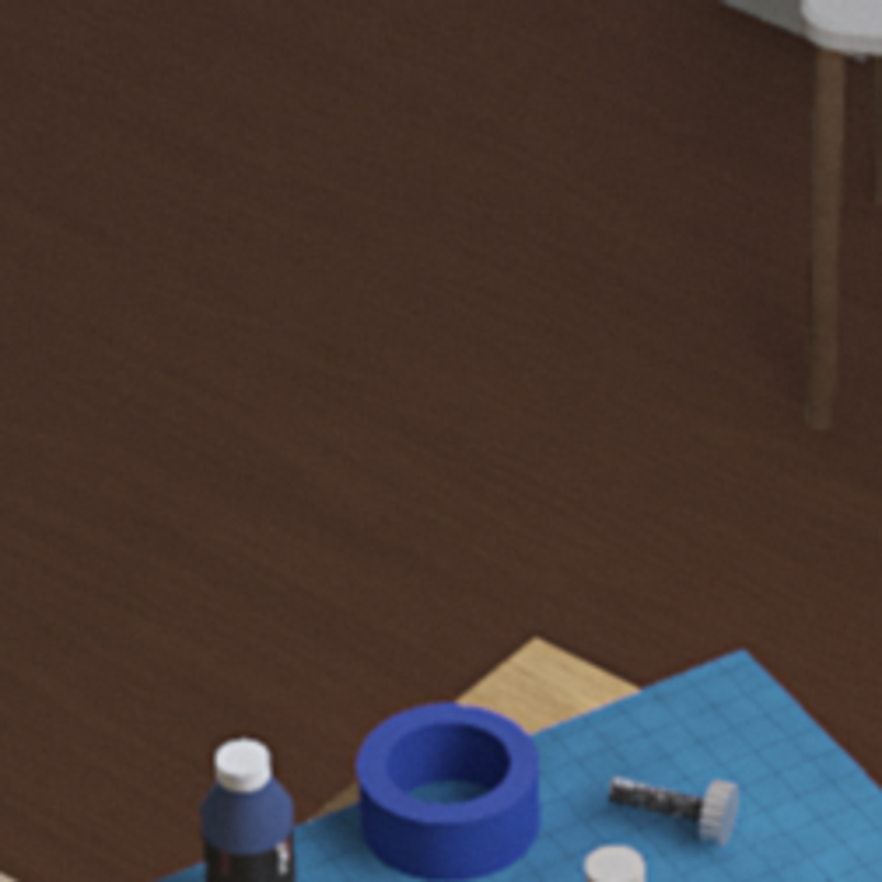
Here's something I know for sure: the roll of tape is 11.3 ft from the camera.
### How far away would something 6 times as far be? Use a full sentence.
That comes to 67.8 ft.

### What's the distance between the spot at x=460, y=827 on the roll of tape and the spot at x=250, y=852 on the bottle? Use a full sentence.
The segment joining the spot at x=460, y=827 on the roll of tape and the spot at x=250, y=852 on the bottle has a length of 0.5 ft.

